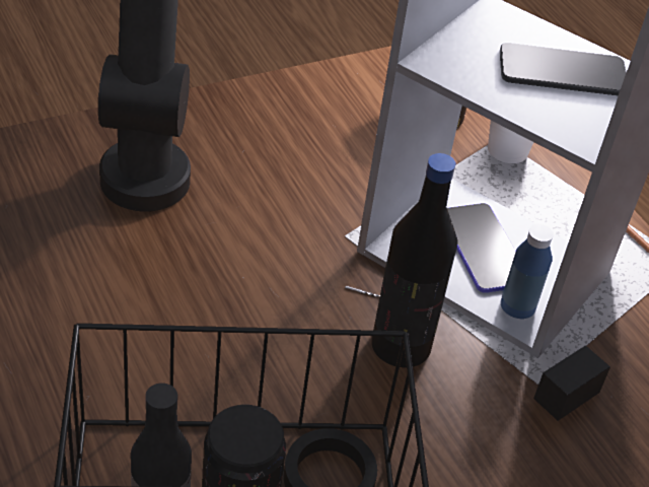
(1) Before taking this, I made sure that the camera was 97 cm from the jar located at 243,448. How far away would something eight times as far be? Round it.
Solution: 776 cm.
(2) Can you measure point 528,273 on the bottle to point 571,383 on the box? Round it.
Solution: 12 cm.
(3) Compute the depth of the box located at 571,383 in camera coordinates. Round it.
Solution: 114 cm.
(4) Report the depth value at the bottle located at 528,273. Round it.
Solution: 119 cm.
